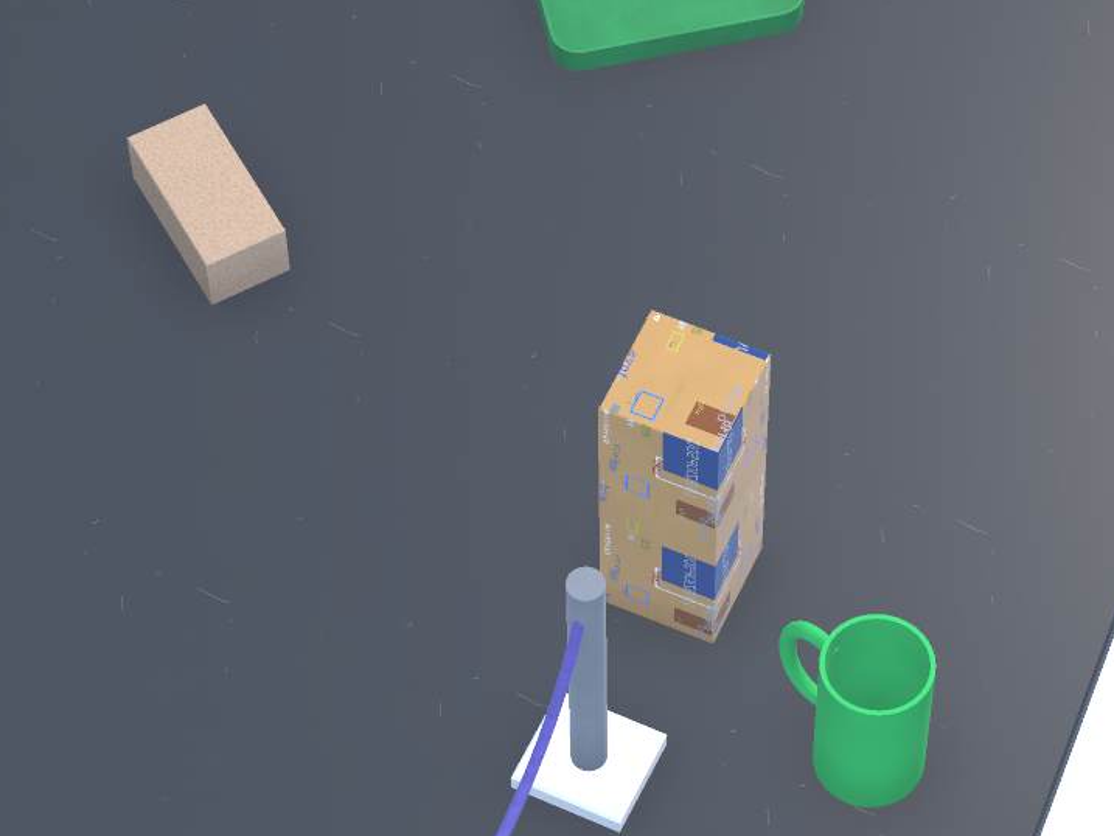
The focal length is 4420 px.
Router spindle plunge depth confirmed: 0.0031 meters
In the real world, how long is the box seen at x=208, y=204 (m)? 0.12 meters.
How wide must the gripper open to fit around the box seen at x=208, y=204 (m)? 0.06 meters.
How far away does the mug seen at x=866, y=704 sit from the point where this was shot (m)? 2.59 meters.
